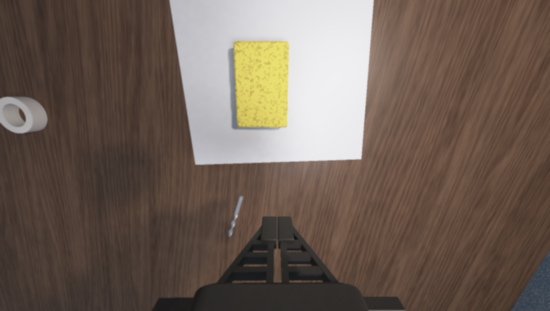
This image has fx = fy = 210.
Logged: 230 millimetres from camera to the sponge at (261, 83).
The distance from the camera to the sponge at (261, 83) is 230 millimetres.
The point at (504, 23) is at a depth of 232 millimetres.
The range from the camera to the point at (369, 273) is 332 millimetres.
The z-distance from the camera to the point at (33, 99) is 264 millimetres.
